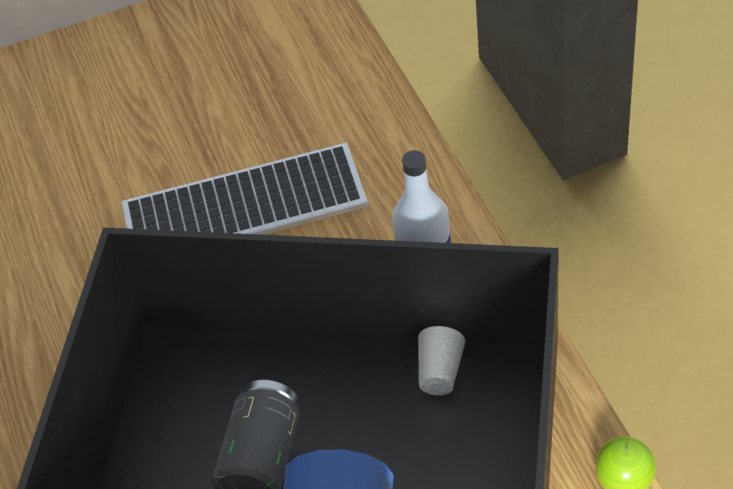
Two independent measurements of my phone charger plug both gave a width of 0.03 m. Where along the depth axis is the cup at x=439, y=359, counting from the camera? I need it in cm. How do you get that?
Actual size ≈ 5.5 cm
Edges: (418, 360), (459, 360)
Apparent size = 459 - 418 = 41 px
Focal length ≈ 1350 px
Distance from the camera = focal length × actual size / apparent size = 1350 × 5.5 / 41 = 181.1 cm
